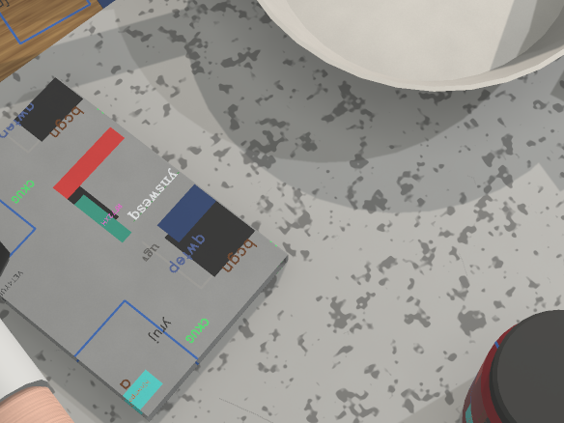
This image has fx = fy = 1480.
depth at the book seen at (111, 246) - 82.4 cm
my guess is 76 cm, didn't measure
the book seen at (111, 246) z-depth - 82.4 cm
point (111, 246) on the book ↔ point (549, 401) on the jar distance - 26 cm
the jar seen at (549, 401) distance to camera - 71.1 cm
